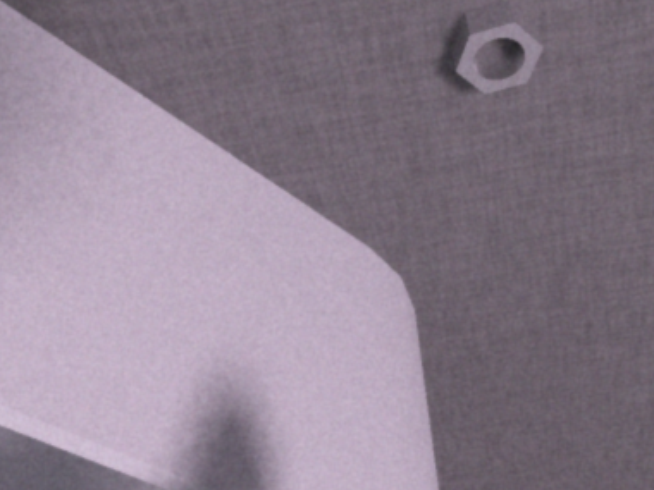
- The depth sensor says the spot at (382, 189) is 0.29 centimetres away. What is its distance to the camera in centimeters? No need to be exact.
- That 0.29 centimetres doesn't fit this picture. I'd estimate 24 centimetres.
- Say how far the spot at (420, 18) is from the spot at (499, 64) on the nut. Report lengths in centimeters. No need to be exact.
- 2 centimetres
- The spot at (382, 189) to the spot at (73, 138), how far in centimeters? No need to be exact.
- 8 centimetres
